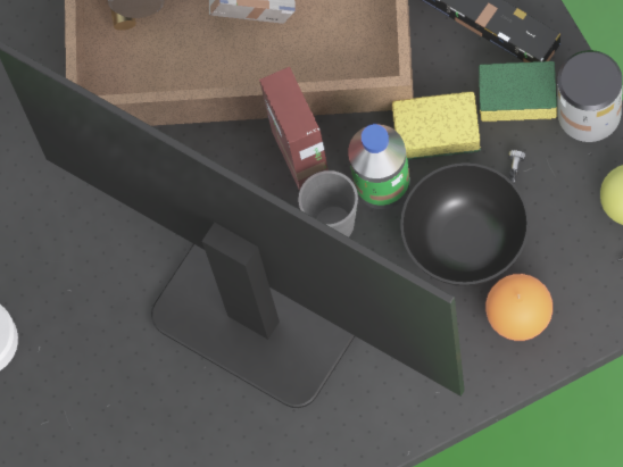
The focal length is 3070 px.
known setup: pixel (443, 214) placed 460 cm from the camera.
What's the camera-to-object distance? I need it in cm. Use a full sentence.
Pixel (443, 214) has a depth from the camera of 460 cm.
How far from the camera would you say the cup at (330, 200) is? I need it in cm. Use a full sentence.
The range from the camera to the cup at (330, 200) is 460 cm.
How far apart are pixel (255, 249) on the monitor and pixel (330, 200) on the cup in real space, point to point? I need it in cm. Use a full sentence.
The 3D distance between pixel (255, 249) on the monitor and pixel (330, 200) on the cup comes to 39 cm.
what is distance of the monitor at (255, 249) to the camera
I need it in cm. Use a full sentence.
The depth of the monitor at (255, 249) is 423 cm.
